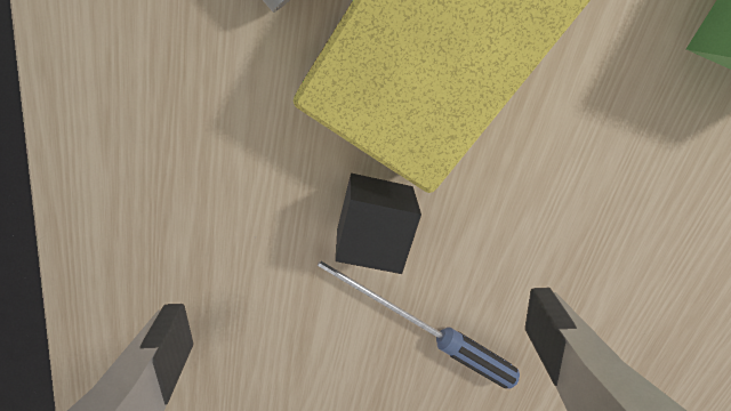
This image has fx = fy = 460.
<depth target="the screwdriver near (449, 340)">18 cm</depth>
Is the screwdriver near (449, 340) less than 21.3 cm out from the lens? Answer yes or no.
Yes.
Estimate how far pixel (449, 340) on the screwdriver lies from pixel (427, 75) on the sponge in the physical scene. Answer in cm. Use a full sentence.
As the crow flies, pixel (427, 75) on the sponge to pixel (449, 340) on the screwdriver is 10.7 cm.
